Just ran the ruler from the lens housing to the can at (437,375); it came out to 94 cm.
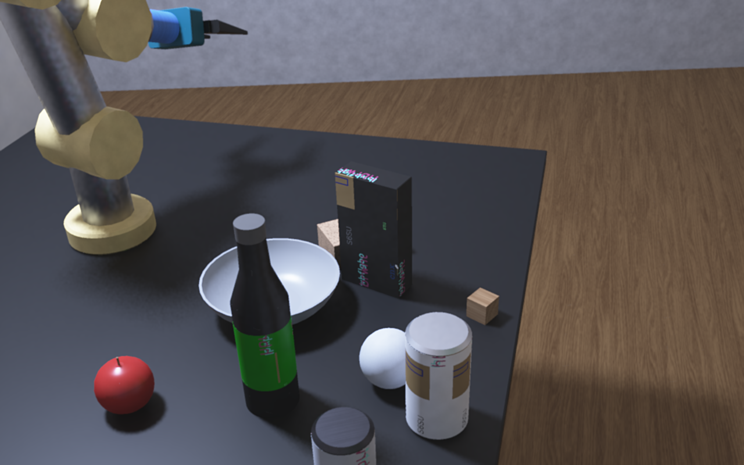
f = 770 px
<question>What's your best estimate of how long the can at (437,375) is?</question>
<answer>It's 16.6 cm long.</answer>
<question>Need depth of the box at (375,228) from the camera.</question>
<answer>121.7 cm from the camera.</answer>
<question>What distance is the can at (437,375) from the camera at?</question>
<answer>That's given as 94 cm.</answer>
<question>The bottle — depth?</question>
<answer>That's 96.3 cm.</answer>
